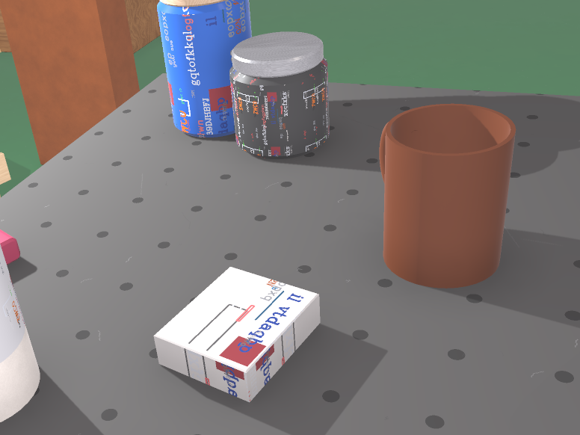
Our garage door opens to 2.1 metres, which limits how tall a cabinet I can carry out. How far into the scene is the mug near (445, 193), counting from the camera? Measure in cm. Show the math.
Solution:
Real size ≈ 12.6 cm
Edges: (430, 286), (451, 104)
Size in the image = √((451 - 430)² + (286 - 104)²) = 183 px
Focal length ≈ 750 px
Distance from the camera = focal length · real size / size in the image = 750 · 12.6 / 183 = 51.6 cm
